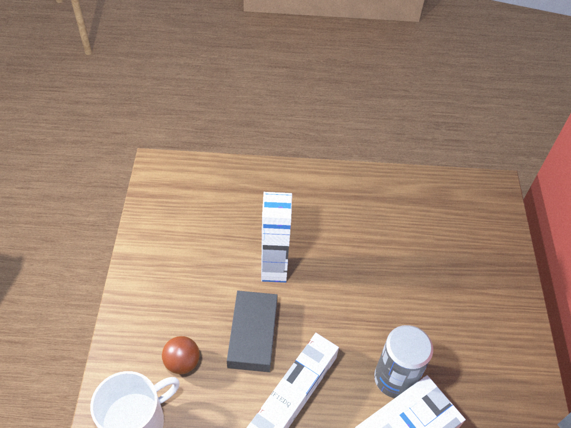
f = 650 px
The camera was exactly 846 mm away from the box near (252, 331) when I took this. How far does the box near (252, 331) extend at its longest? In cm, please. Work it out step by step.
Distance = 84.6 cm, as given
Endpoints: (247, 370), (256, 292)
Size in the image = sqrt((256 - 247)^2 + (370 - 292)^2) = 79 px
Real size = distance * size in the image / focal length = 84.6 * 79 / 650 = 10.3 cm
